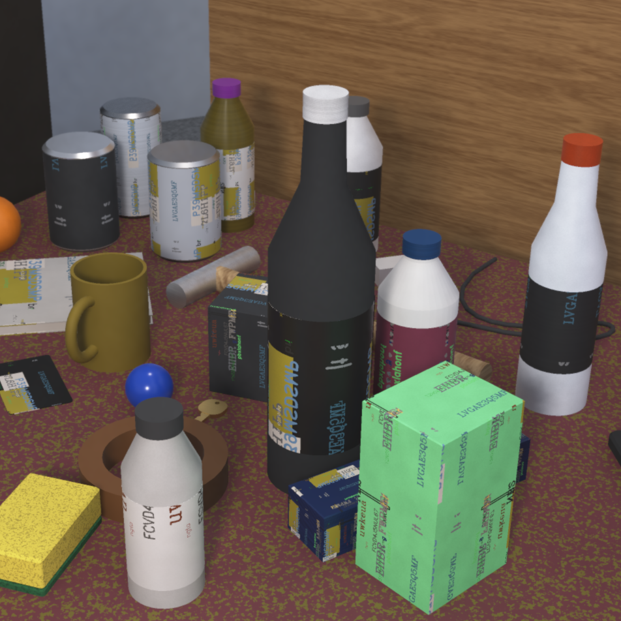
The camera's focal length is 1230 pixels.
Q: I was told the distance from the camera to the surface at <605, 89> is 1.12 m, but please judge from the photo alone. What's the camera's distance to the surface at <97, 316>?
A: Roughly 1.046 m.
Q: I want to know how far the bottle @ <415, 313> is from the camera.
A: Roughly 0.949 m.
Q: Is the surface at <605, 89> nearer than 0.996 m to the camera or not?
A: No.
